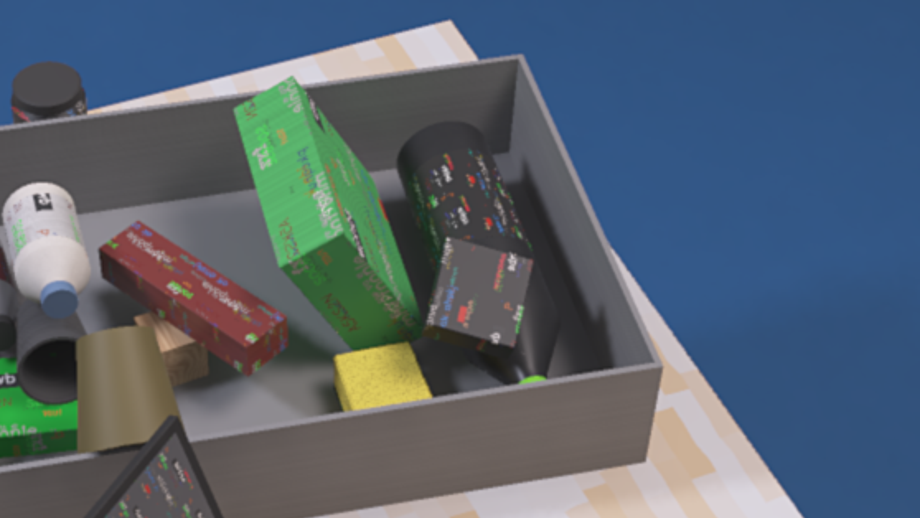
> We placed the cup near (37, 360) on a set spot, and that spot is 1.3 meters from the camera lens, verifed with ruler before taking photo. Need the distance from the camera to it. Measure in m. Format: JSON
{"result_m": 1.3}
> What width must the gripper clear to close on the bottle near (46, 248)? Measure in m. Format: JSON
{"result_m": 0.04}
